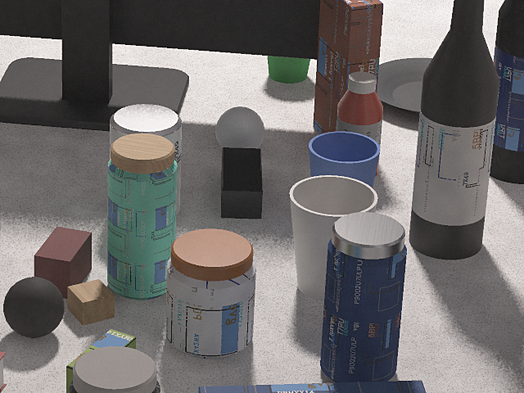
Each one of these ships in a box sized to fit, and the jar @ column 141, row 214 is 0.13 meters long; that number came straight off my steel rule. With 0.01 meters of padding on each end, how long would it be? 0.15 meters
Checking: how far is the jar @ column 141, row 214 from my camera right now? 1.47 meters
